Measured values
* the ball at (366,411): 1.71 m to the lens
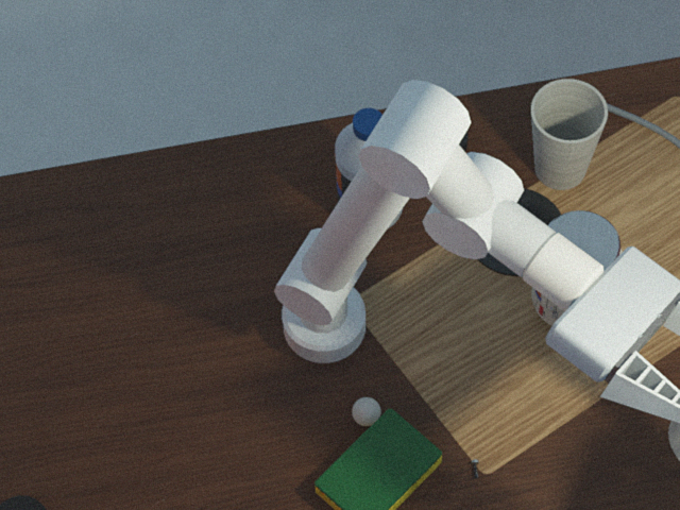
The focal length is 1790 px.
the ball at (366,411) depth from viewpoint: 1.71 m
